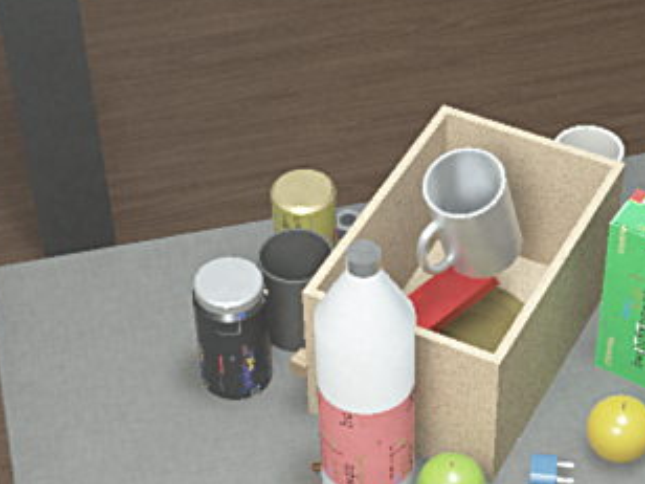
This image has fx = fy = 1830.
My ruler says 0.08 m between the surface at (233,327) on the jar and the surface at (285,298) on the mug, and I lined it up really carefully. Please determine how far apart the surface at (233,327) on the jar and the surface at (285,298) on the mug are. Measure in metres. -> 0.08 m
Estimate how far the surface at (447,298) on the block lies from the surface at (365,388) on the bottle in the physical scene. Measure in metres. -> 0.26 m
